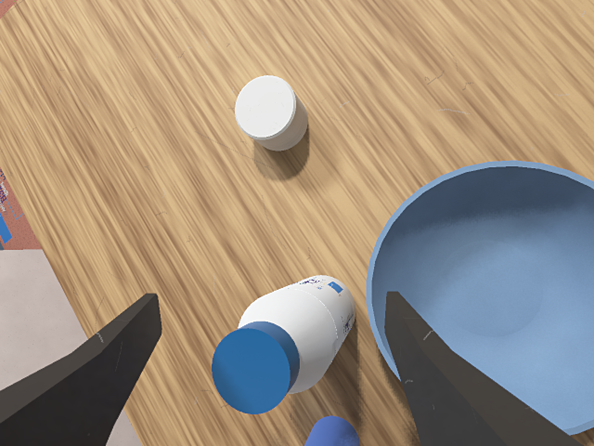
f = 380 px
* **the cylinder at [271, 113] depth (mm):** 238
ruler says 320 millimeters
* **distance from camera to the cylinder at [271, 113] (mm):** 320
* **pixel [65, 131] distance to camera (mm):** 435
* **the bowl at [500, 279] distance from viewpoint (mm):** 304
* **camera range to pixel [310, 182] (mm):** 355
